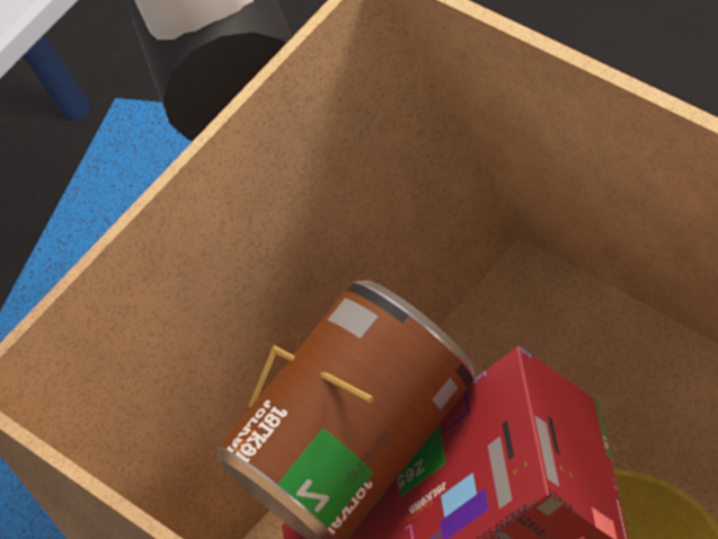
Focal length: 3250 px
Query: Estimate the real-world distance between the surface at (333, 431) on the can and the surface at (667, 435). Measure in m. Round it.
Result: Around 0.2 meters
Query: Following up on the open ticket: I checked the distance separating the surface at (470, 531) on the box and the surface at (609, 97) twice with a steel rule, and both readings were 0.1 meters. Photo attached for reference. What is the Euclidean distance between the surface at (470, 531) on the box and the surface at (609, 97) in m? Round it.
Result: 0.1 meters
